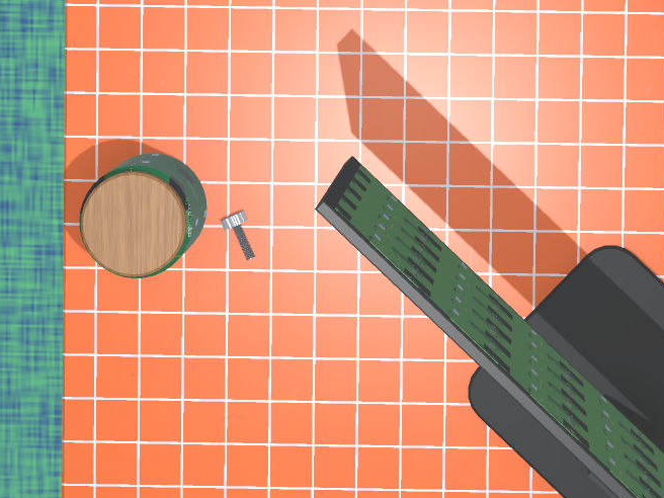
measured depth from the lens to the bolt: 2.76 m
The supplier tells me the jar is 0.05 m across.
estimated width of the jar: 0.05 m
